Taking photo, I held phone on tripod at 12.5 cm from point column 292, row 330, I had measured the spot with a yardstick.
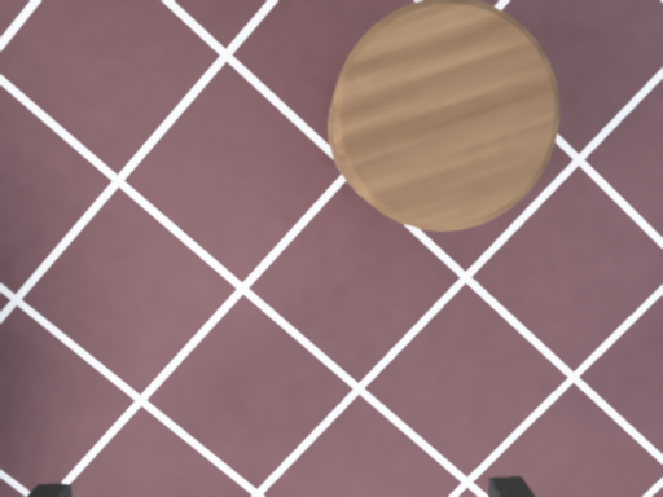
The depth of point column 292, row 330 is 12.5 cm.
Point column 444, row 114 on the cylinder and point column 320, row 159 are 3.8 cm apart.
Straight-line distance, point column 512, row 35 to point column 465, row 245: 4.9 cm.
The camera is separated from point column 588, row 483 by 13.3 cm.
